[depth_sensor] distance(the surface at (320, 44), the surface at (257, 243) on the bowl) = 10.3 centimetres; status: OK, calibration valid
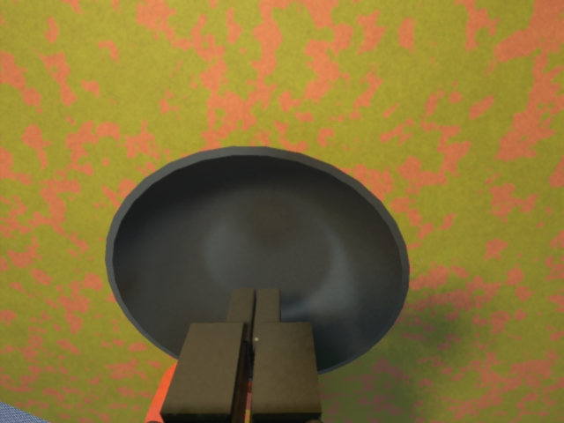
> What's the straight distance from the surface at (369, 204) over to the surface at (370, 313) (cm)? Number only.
7.4
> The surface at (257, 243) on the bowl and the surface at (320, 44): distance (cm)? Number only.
10.3
